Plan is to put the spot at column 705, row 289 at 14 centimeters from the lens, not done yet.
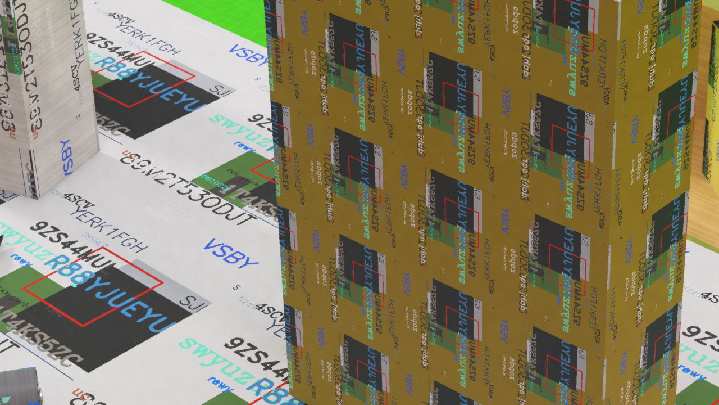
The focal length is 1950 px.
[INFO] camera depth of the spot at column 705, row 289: 105.1 centimeters
